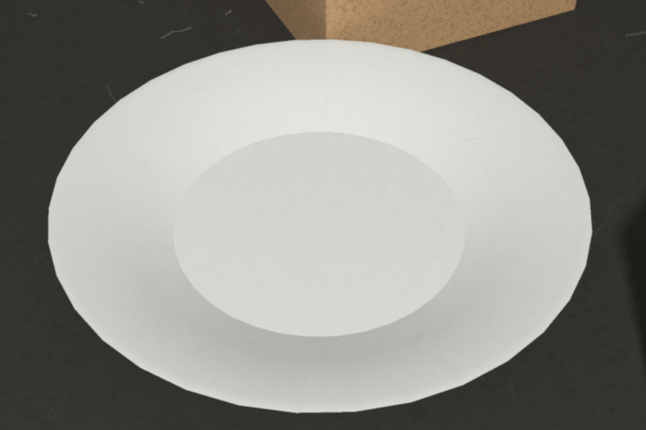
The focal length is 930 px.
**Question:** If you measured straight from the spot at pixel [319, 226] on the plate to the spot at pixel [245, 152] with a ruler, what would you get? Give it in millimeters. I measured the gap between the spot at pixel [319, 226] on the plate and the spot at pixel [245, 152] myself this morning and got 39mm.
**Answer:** 39mm

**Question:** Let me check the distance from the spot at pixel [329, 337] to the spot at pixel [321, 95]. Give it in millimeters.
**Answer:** 92mm

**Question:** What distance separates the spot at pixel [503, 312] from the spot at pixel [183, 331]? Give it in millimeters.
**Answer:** 77mm

